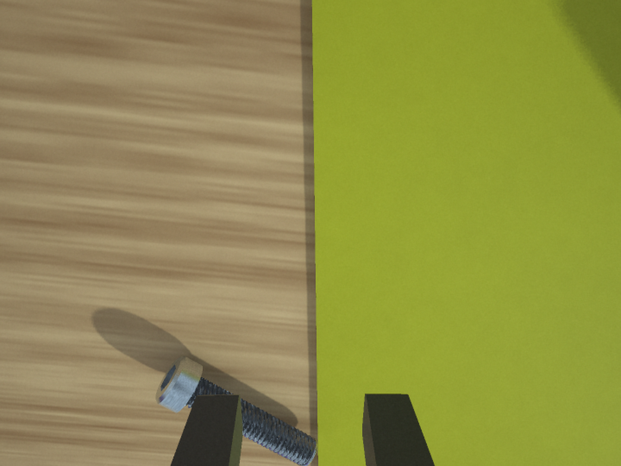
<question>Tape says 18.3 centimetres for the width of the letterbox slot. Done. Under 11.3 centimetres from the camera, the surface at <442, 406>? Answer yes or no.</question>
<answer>No.</answer>
